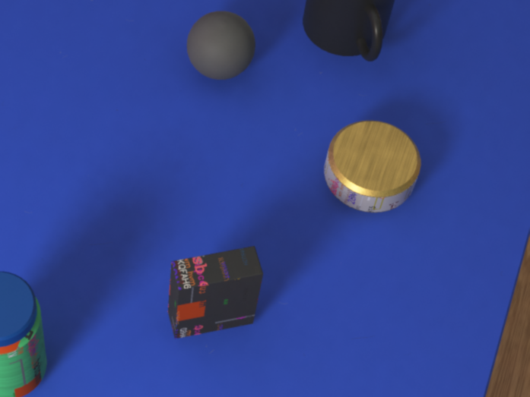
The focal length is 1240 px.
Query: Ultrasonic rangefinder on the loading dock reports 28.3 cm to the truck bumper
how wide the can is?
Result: 8.3 cm
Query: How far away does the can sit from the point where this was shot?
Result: 113 cm
